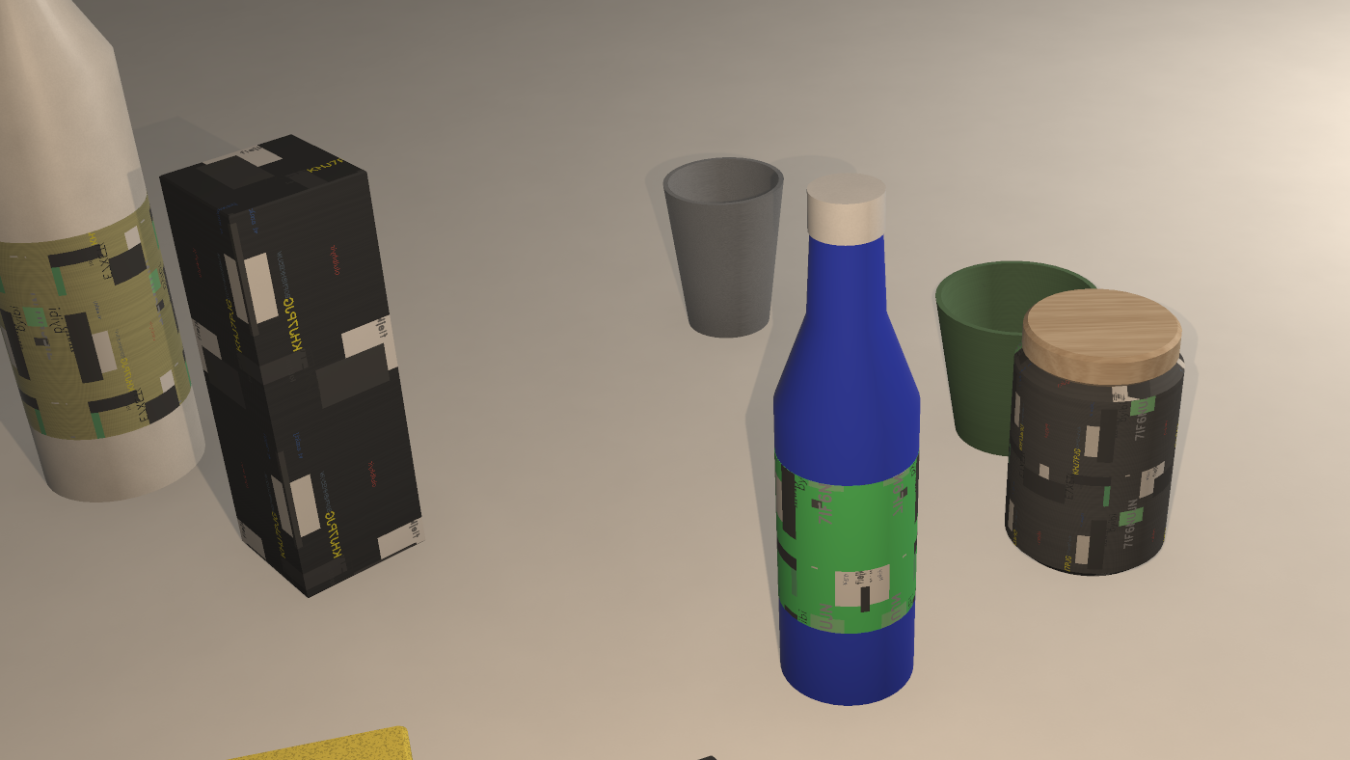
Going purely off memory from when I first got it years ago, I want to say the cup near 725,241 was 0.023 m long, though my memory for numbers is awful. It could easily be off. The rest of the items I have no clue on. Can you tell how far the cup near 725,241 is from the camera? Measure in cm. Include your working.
Actual span ≈ 11.1 cm
Endpoints: (718, 157), (751, 333)
Span in pixels = √((751 - 718)² + (333 - 157)²) = 179 px
Focal length ≈ 1620 px
Depth = focal length × actual span / span in pixels = 1620 × 11.1 / 179 = 100.5 cm
